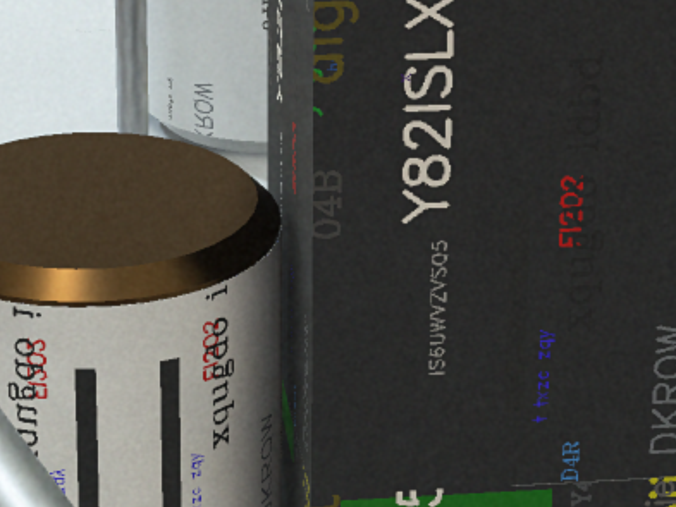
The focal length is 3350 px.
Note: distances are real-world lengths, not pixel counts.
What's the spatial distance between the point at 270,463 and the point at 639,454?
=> Looks like 6.5 cm.
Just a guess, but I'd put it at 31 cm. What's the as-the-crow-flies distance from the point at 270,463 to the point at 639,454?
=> It's about 6.5 cm.
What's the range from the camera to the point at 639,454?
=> Looks like 57.5 cm.
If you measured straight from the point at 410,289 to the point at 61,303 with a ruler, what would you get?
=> About 5.8 cm, straight-line.
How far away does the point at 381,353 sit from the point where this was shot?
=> Roughly 56.1 cm from the viewpoint.
